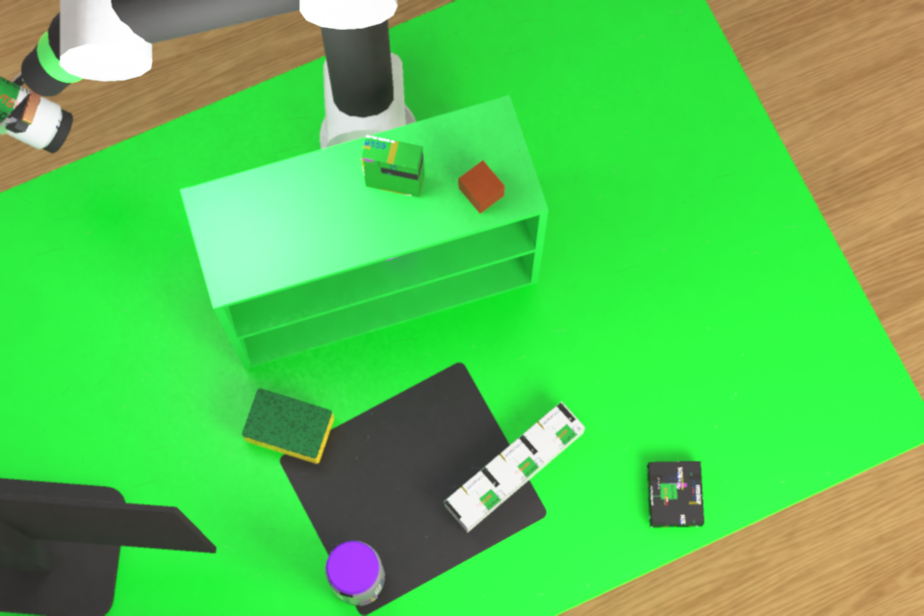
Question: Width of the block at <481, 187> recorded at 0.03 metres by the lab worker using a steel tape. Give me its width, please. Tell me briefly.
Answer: 0.03 metres

